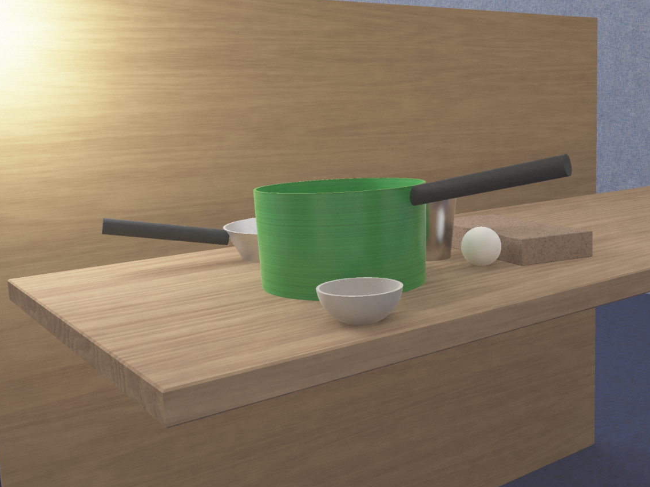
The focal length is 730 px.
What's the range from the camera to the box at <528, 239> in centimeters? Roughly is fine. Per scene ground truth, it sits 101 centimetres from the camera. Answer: The answer is 101 centimetres.
